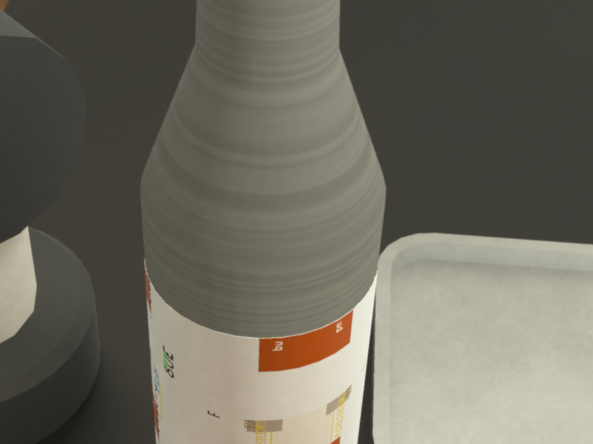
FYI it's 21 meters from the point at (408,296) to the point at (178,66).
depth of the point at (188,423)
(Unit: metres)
0.307 meters
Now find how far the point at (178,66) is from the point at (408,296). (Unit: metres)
That 21 meters doesn't fit this picture. I'd estimate 0.188 meters.
